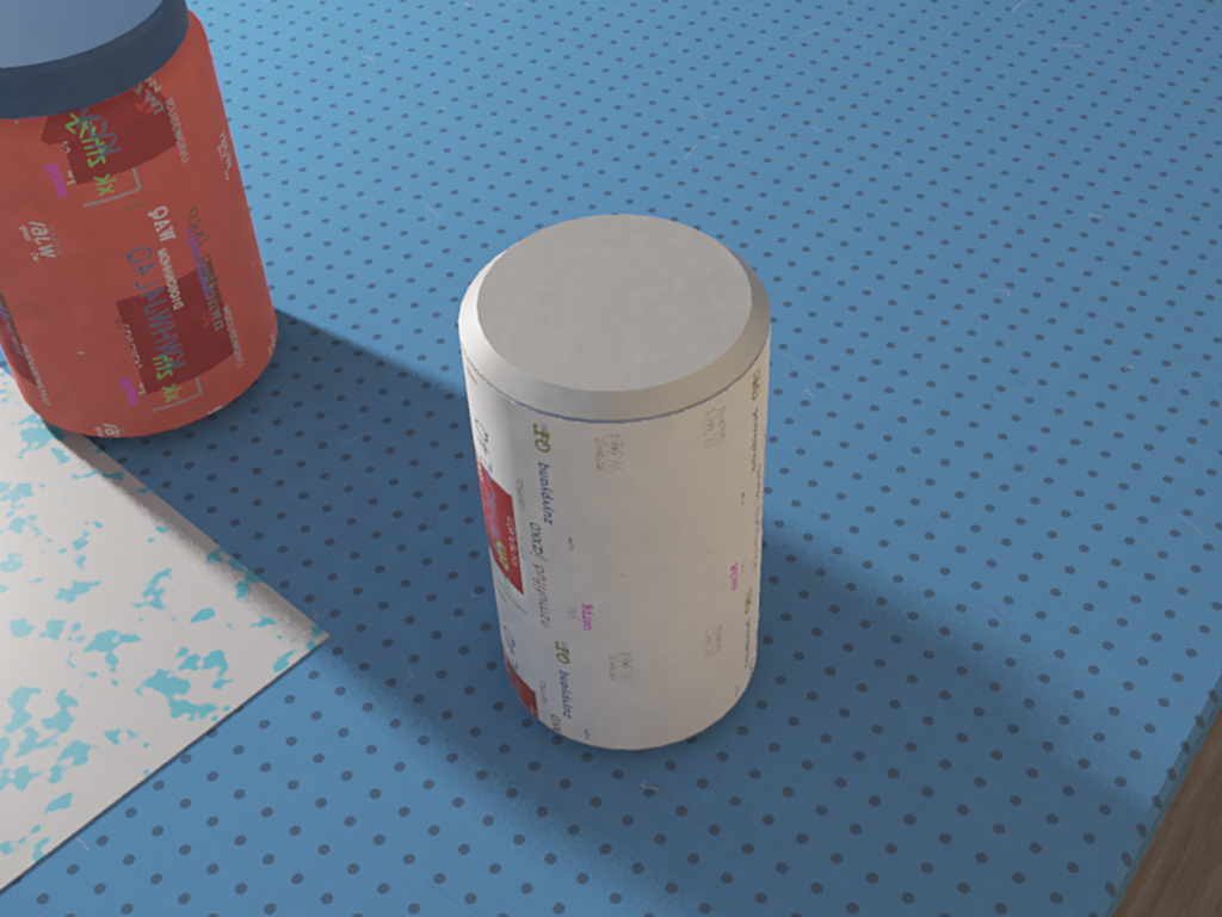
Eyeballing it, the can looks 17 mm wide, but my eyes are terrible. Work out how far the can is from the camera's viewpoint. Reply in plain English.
It's 326 mm away.
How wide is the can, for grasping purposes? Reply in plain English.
Close to 63 mm.
